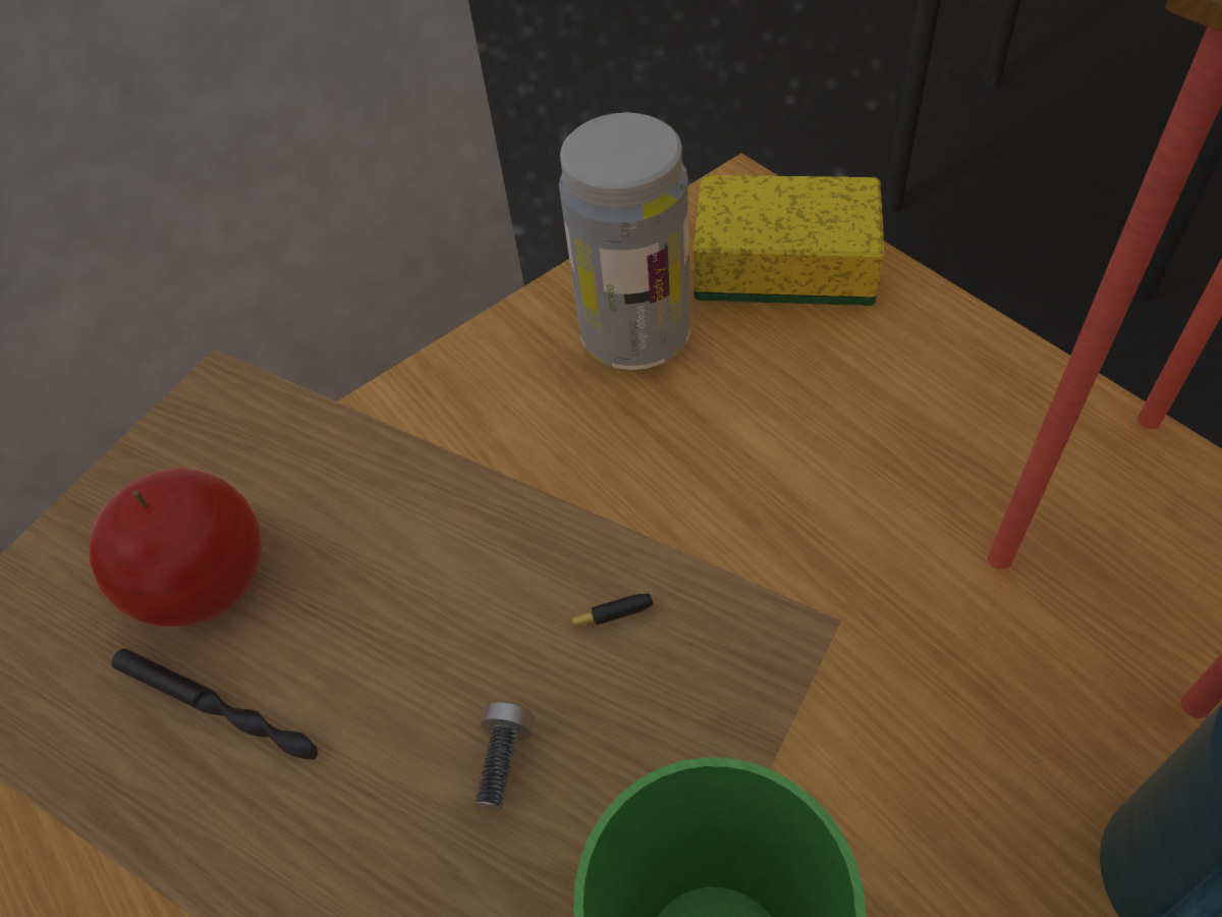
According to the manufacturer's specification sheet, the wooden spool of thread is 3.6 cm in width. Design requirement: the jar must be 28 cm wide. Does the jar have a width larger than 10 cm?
Nope.
